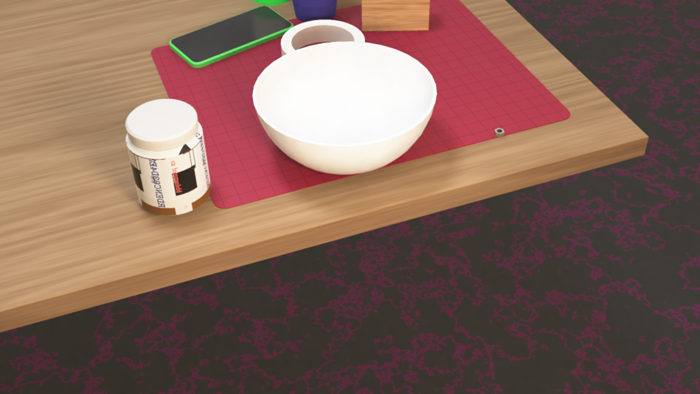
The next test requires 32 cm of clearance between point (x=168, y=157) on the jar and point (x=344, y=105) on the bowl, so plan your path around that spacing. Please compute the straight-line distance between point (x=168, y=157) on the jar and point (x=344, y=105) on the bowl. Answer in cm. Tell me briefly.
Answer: ~24.1 cm
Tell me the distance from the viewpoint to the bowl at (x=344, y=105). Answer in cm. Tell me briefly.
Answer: Around 100.2 cm.
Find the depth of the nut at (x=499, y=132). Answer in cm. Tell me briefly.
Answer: Approximately 97.4 cm.
